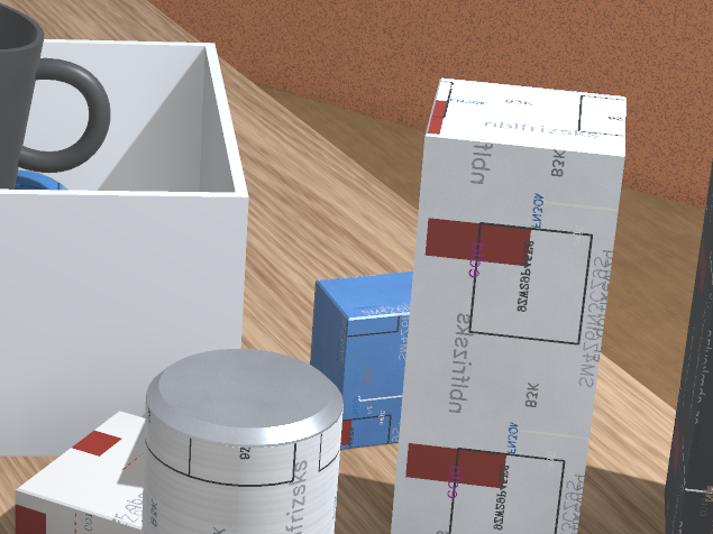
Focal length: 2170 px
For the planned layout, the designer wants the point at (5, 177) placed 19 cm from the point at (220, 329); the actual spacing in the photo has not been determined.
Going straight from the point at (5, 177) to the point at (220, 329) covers 14.3 cm.
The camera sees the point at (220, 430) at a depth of 69.7 cm.
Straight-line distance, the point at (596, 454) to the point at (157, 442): 29.8 cm.
